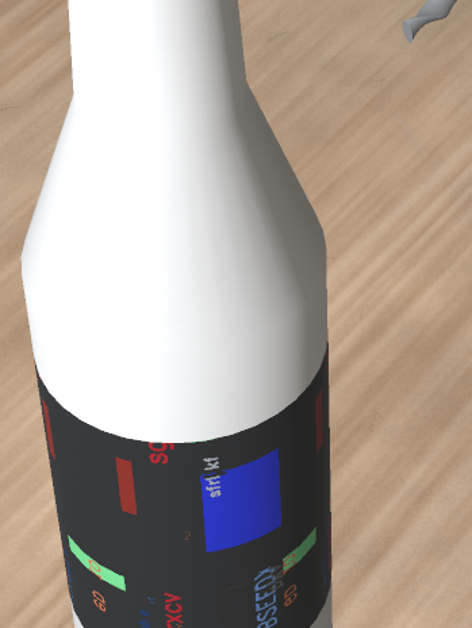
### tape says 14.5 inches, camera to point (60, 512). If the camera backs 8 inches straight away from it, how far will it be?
It works out to 22.5 inches.

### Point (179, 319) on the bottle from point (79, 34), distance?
I get 1.7 inches.

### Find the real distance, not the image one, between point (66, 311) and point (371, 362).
It comes to 6.2 inches.

